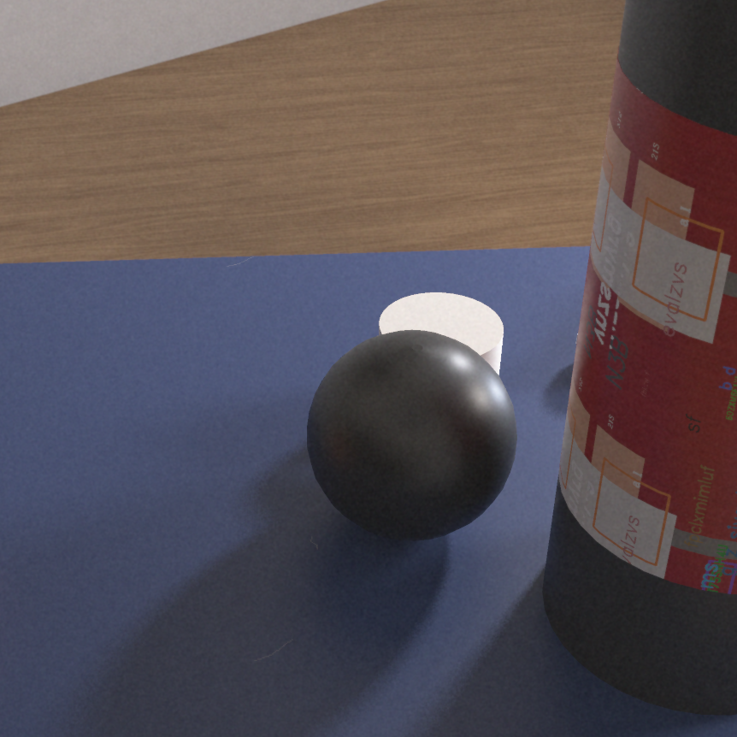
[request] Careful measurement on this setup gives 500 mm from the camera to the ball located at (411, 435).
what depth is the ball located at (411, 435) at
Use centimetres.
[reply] According to the information above, 50 centimetres.
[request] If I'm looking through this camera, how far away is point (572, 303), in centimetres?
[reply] The camera is 69.3 centimetres from point (572, 303).
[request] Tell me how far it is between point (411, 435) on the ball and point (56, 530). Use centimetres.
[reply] 14.6 centimetres
